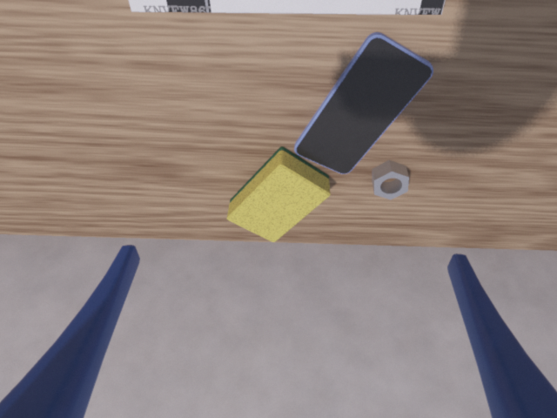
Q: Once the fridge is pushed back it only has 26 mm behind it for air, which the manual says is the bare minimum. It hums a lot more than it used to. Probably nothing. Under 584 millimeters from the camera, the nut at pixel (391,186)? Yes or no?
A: yes
